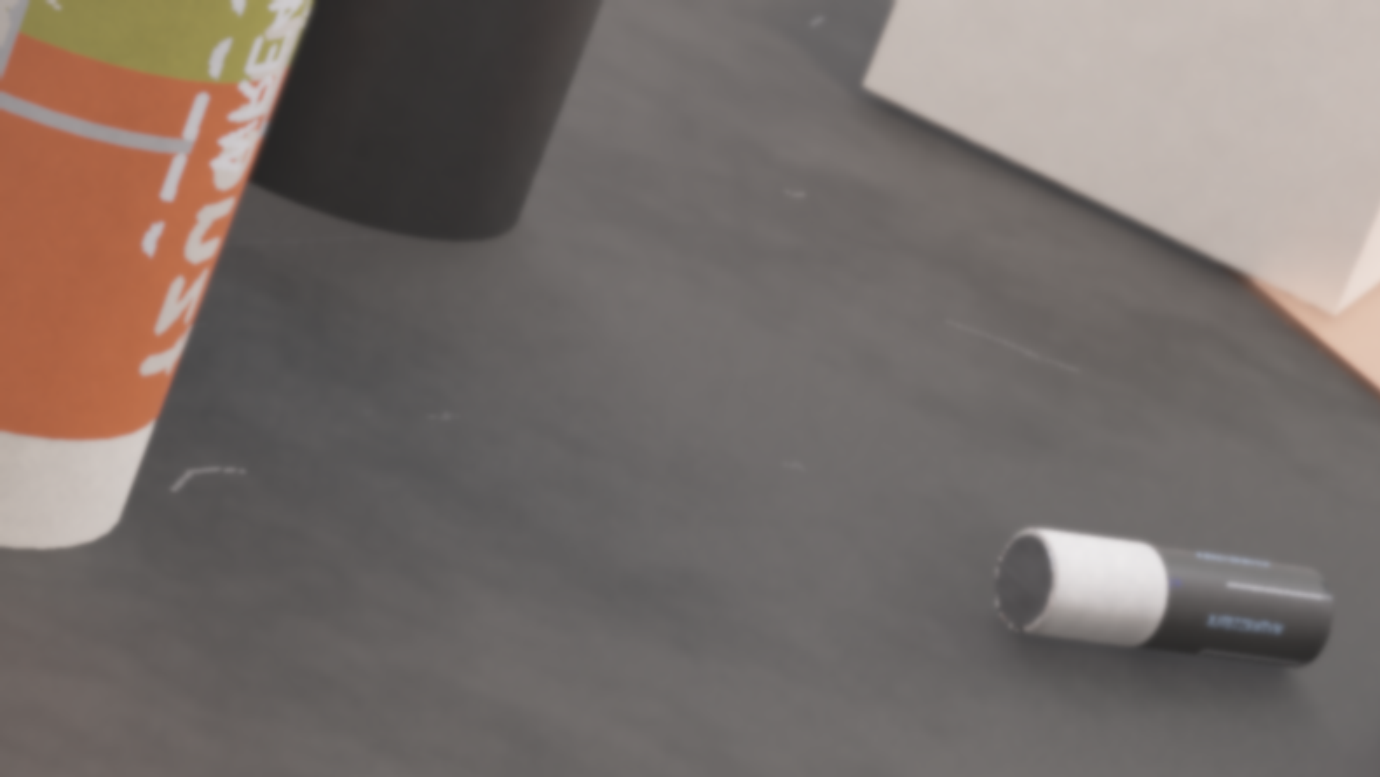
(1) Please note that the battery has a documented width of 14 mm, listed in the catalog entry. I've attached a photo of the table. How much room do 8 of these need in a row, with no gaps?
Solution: 112 mm
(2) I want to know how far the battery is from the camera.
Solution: 987 mm
